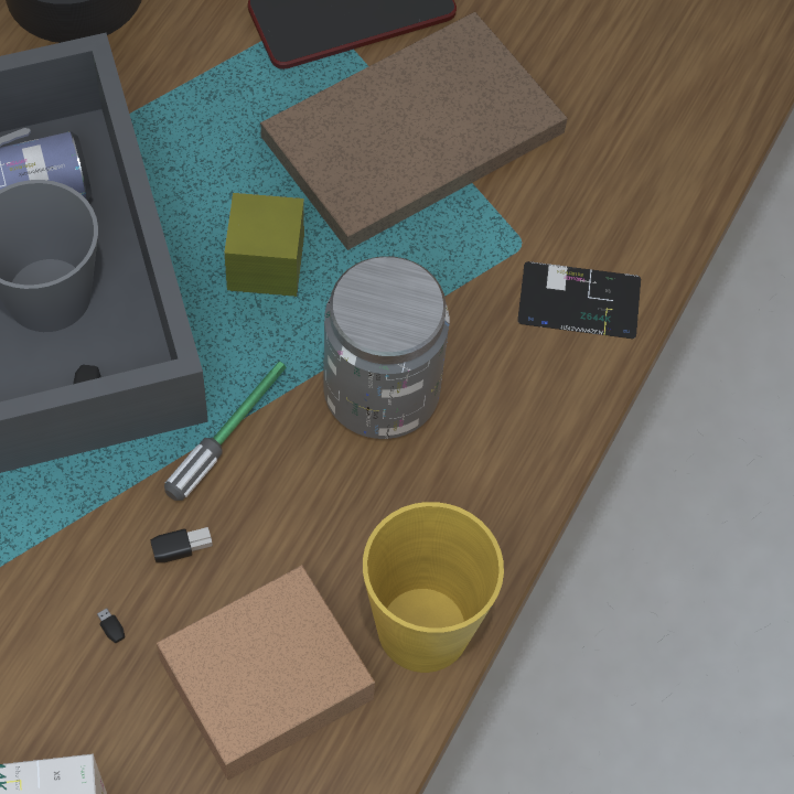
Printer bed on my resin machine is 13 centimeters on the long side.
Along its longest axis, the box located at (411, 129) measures 20 centimeters.
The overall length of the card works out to 9 centimeters.
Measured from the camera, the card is 134 centimeters away.
